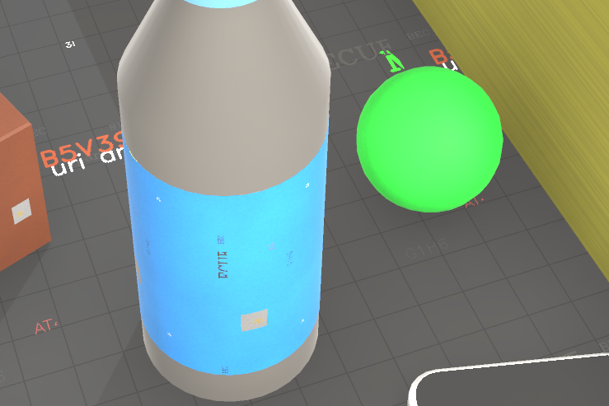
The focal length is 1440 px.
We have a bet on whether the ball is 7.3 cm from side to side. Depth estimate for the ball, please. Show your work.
Physical size: about 4.8 cm
Edge pixels: (378, 88), (480, 190)
Apparent size = sqrt((480 - 378)^2 + (190 - 88)^2) = 144 px
Depth = focal length * physical size / apparent size = 1440 * 4.8 / 144 = 48.0 cm
